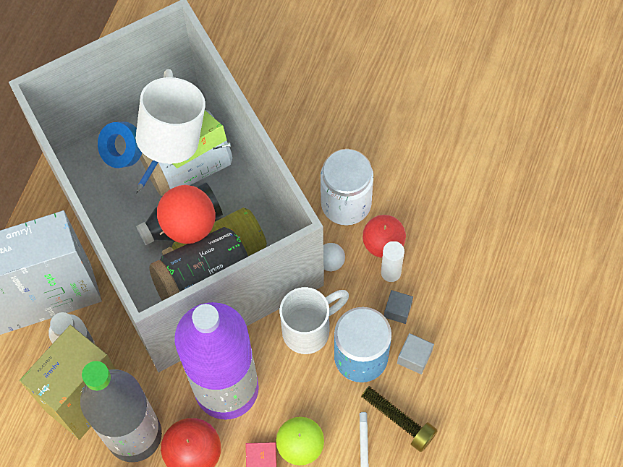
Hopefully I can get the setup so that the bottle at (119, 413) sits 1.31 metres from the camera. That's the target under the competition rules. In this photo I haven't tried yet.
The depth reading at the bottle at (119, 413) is 1.51 metres.
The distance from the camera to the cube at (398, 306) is 1.74 metres.
